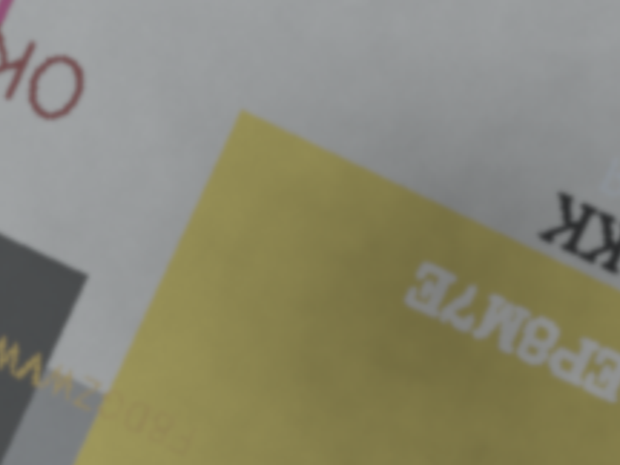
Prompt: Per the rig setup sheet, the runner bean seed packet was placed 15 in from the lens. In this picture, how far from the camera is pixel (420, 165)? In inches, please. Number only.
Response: 6.5

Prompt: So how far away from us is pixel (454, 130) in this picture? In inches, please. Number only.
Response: 6.5

